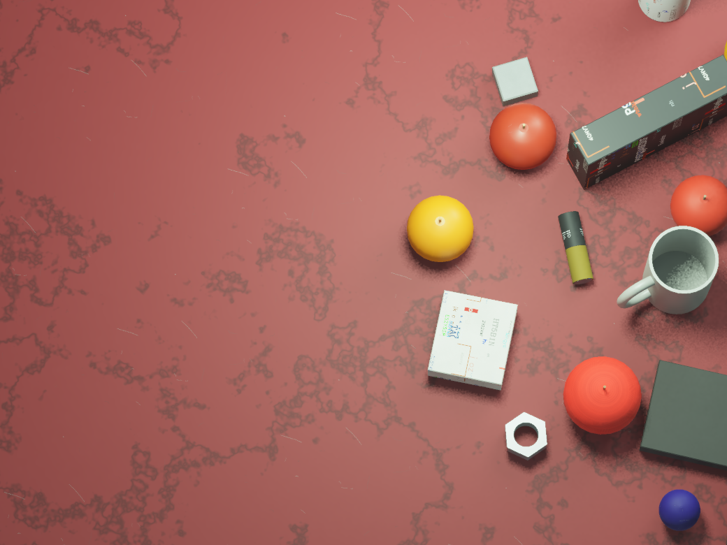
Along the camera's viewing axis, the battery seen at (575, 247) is 2.7 m out.
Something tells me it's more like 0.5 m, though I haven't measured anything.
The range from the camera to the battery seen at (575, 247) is 2.7 m.
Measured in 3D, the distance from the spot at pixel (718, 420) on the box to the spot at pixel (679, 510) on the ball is 0.1 m.
